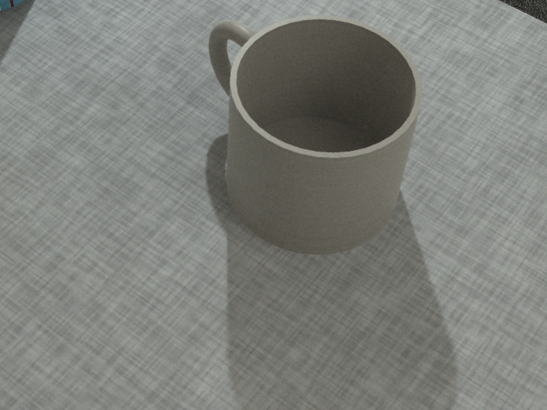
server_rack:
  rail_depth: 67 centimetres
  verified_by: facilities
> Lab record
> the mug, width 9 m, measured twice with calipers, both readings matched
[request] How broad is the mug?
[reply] Roughly 9 centimetres. The 9 m figure must have the wrong number or unit.
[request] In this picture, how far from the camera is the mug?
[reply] about 59 centimetres
